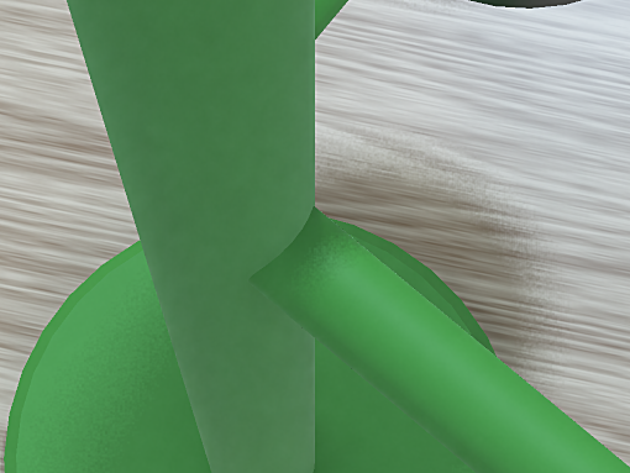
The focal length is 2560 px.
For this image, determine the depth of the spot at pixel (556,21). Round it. 59 centimeters
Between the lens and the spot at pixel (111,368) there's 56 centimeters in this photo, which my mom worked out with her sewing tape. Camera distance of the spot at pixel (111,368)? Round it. 56 centimeters
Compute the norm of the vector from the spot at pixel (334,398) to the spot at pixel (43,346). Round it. 6 centimeters
